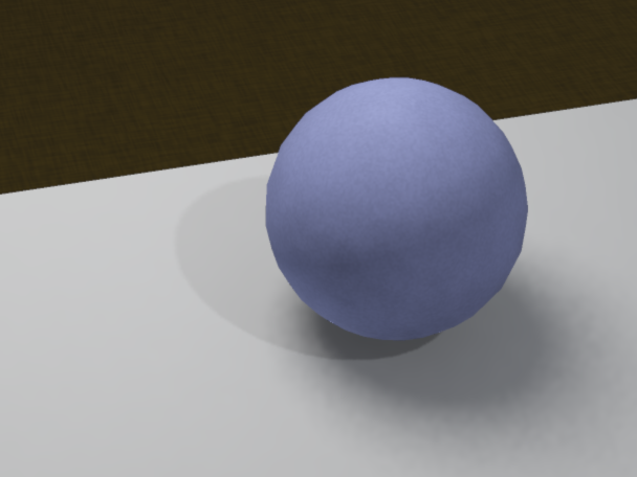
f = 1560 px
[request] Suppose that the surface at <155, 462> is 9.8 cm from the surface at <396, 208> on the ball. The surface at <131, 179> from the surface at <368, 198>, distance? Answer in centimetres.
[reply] approximately 13.2 centimeters
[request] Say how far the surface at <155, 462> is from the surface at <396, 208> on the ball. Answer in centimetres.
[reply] 9.8 centimeters
